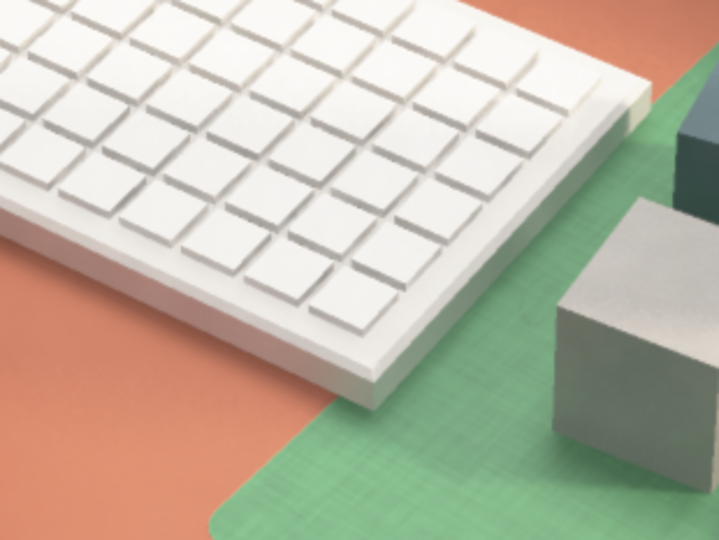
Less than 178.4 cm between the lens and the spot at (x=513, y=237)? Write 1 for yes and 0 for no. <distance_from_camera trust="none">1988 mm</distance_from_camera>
1
